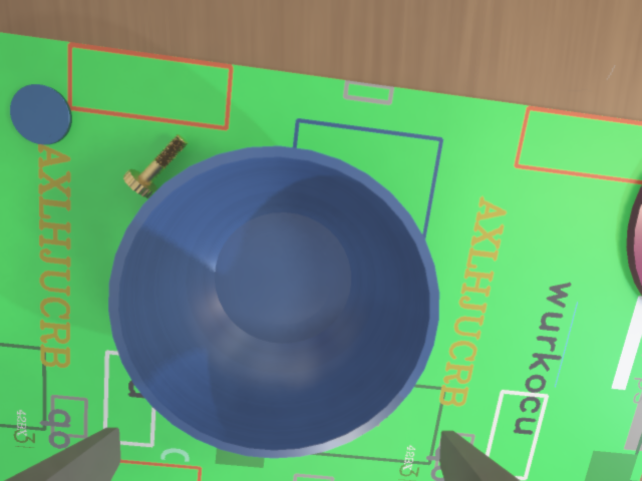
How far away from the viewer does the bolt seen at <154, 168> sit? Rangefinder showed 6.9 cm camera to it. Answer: The bolt seen at <154, 168> has a depth from the camera of 6.9 cm.
